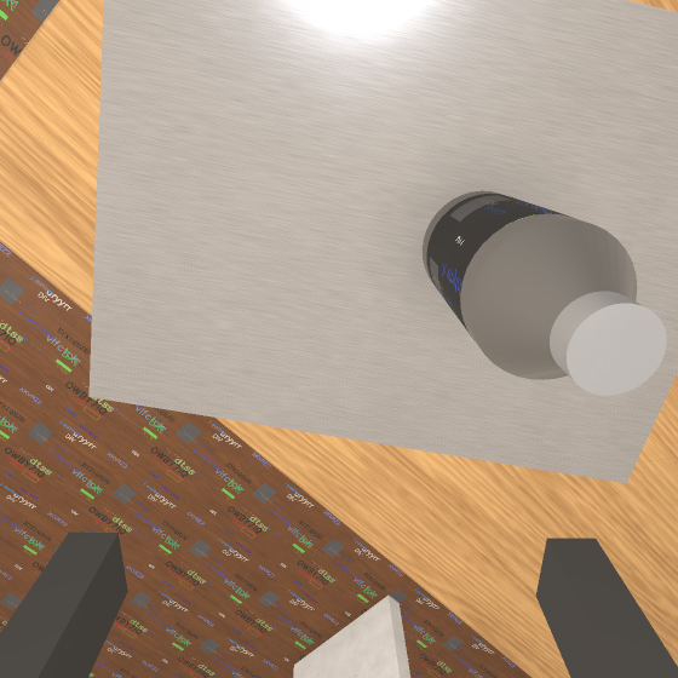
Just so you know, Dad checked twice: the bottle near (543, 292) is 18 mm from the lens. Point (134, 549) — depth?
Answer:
about 149 centimeters
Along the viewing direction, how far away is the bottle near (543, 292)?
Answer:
18 mm can't be right. It looks like about 18 centimeters.
